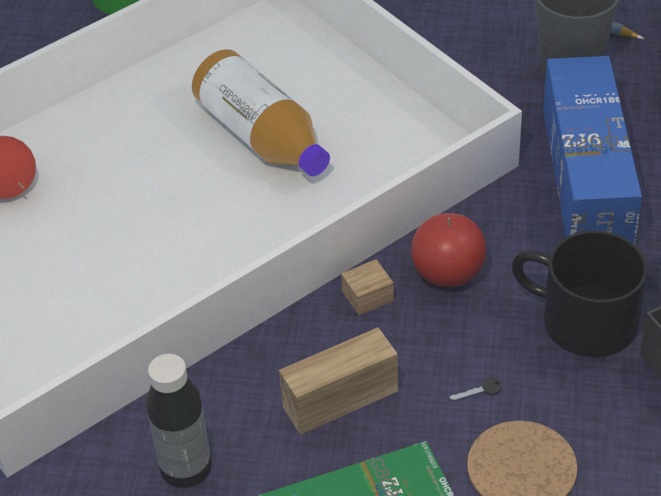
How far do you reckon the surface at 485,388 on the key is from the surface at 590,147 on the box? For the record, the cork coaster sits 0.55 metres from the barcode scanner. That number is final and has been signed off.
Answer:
0.27 metres
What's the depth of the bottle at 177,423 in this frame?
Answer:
1.26 metres
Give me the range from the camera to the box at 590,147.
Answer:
1.49 metres
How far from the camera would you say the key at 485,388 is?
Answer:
1.38 metres
